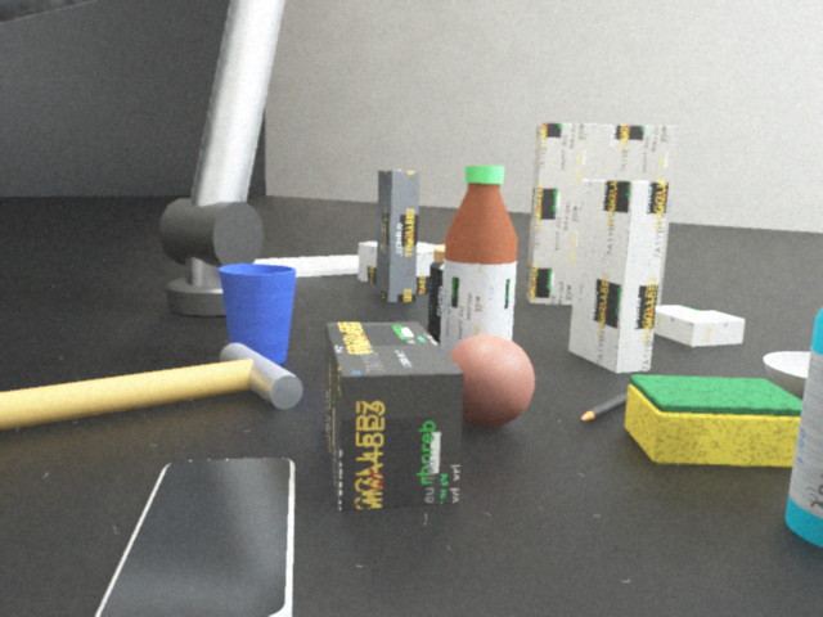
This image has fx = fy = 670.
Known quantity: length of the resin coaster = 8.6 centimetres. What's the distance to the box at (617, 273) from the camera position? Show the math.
Actual span ≈ 17.5 cm
Endpoints: (610, 369), (625, 182)
Span in pixels = √((625 − 610)² + (369 − 182)²) = 188 px
Depth = focal length × actual span / span in pixels = 670 × 17.5 / 188 = 62.4 cm
